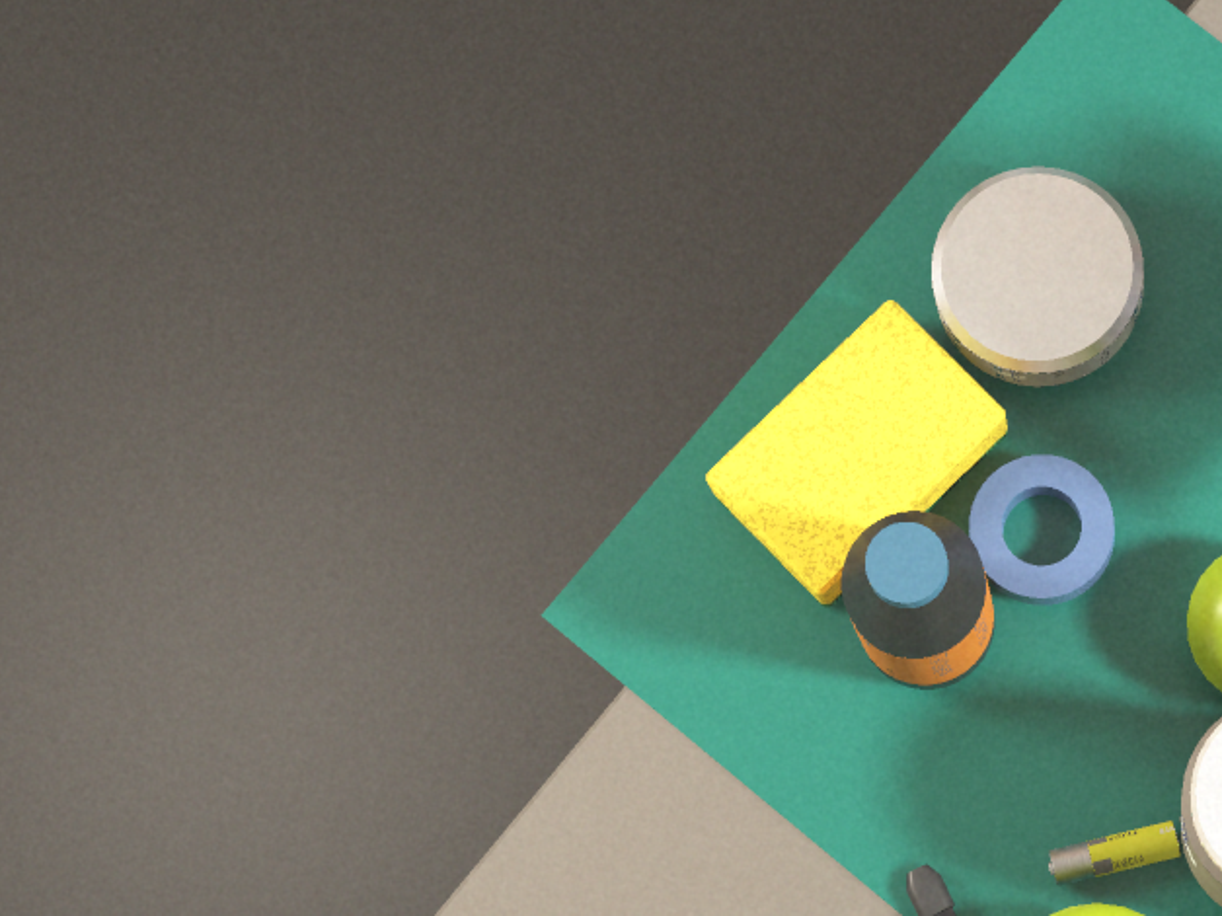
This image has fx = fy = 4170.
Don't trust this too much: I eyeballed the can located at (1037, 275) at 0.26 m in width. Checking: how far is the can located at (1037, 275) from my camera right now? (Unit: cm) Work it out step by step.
True size ≈ 8.4 cm
Endpoints: (932, 275), (1143, 275)
Size in the image = 1143 - 932 = 211 px
Depth = focal length × true size / size in the image = 4170 × 8.4 / 211 = 166.0 cm
